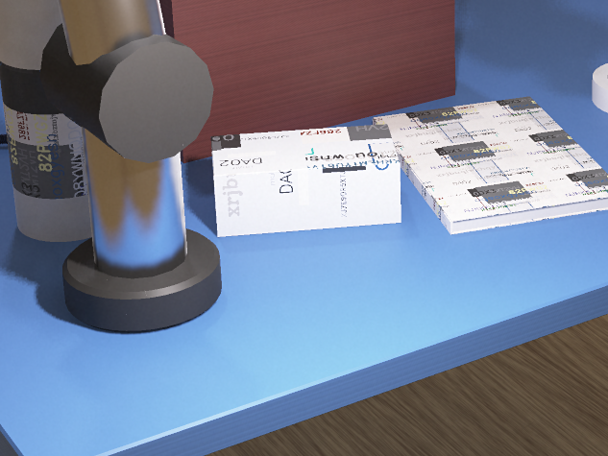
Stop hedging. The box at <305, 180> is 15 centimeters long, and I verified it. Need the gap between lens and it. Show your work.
True span = 15.0 cm (given)
Edge pixels: (215, 186), (399, 173)
Apparent span = √((399 - 215)² + (186 - 173)²) = 184 px
Focal length ≈ 1700 px
Depth = focal length × true span / apparent span = 1700 × 15.0 / 184 = 138.6 cm
